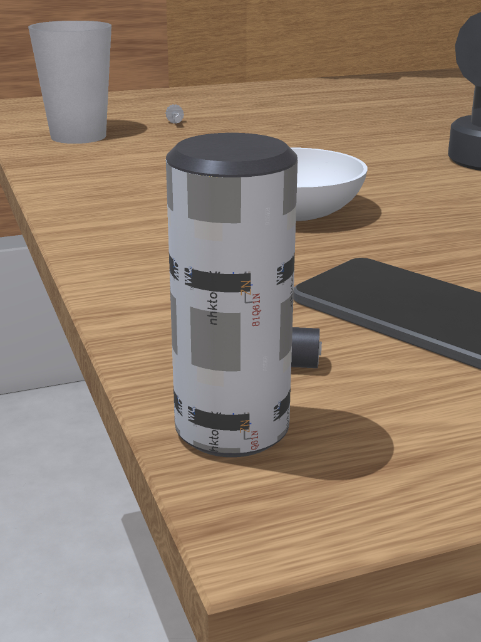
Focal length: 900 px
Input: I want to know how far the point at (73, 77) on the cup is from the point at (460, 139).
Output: 366 mm
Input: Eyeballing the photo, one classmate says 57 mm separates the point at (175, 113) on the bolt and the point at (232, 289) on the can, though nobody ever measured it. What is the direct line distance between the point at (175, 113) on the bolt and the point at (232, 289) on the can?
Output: 630 mm
